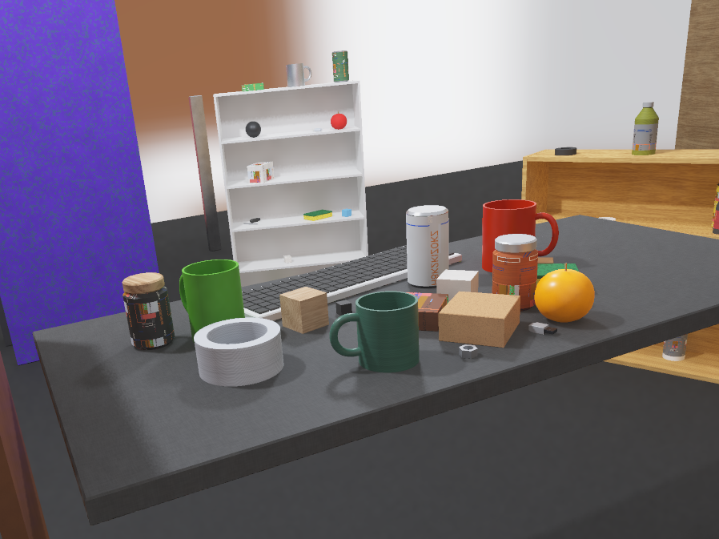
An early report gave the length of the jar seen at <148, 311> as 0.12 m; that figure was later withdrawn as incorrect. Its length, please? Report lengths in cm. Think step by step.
Distance ≈ 93.1 cm
Endpoints: (141, 273), (154, 348)
Size in the image = sqrt((154 - 141)^2 + (348 - 273)^2) = 76 px
Focal length ≈ 680 px
Physical size = distance * size in the image / focal length = 93.1 * 76 / 680 = 10.4 cm
